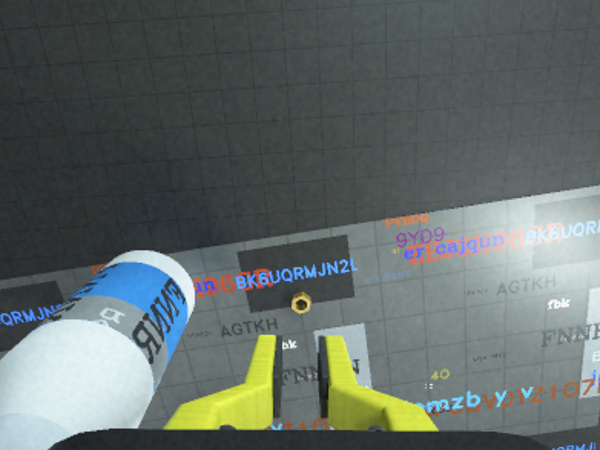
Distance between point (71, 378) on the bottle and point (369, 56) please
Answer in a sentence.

Going straight from point (71, 378) on the bottle to point (369, 56) covers 16.7cm.

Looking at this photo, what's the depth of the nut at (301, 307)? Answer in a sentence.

Along the camera's viewing axis, the nut at (301, 307) is 20.2cm out.

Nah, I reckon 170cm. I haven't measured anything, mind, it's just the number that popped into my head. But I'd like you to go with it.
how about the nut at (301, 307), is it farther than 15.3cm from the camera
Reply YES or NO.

YES

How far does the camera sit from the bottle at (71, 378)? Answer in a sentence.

The distance between the lens and the bottle at (71, 378) is 11.3cm.

